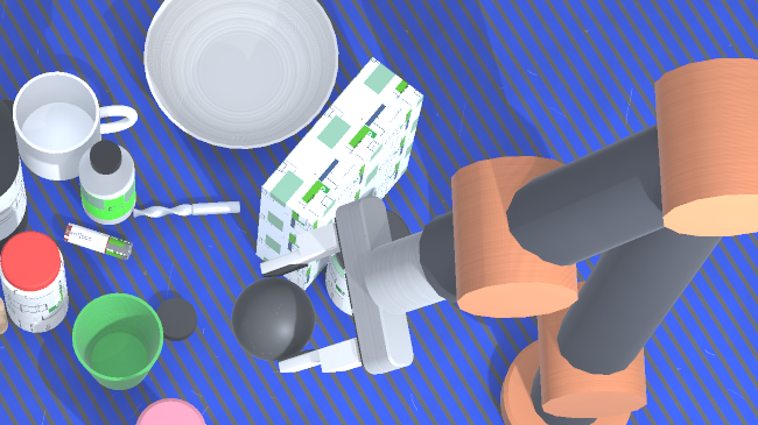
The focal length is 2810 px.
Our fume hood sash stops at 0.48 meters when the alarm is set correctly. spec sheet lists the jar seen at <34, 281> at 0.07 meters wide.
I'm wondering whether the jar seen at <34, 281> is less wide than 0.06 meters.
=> nope
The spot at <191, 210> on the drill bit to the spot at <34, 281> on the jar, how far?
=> 0.28 meters
